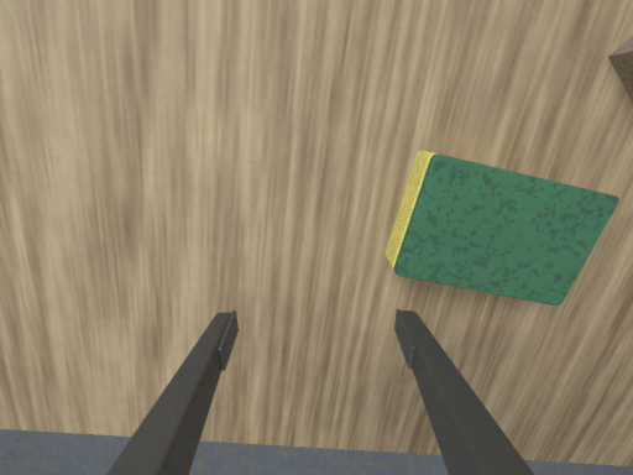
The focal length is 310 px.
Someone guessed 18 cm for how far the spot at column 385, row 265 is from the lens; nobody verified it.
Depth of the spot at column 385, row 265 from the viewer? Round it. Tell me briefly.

I'd estimate 20 cm.

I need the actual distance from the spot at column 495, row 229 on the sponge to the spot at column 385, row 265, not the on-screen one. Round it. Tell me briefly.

They're about 7 cm apart.

